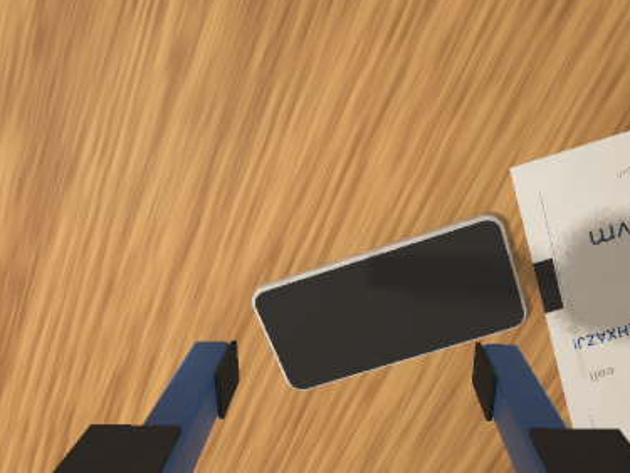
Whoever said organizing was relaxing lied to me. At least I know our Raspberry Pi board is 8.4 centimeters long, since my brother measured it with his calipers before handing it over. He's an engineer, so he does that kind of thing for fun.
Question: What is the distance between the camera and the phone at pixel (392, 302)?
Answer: 25.1 centimeters

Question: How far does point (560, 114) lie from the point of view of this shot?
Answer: 21.8 centimeters

